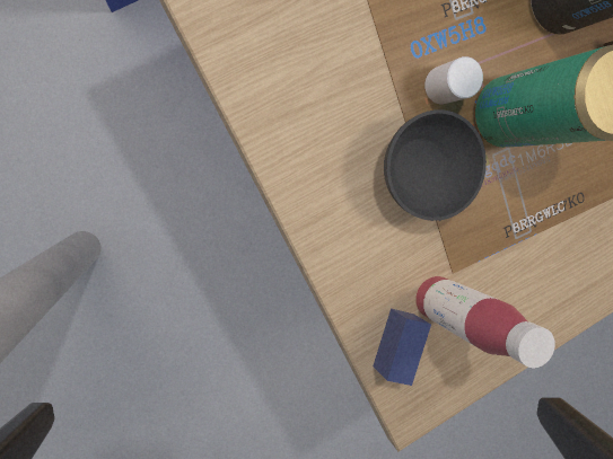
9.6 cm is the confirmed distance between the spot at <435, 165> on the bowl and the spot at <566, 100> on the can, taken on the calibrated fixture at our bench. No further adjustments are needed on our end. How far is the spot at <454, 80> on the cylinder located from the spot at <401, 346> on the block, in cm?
Measured in 3D, the distance from the spot at <454, 80> on the cylinder to the spot at <401, 346> on the block is 18.6 cm.
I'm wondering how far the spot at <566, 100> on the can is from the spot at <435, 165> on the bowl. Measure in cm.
The vector from the spot at <435, 165> on the bowl to the spot at <566, 100> on the can has a length of 9.6 cm.
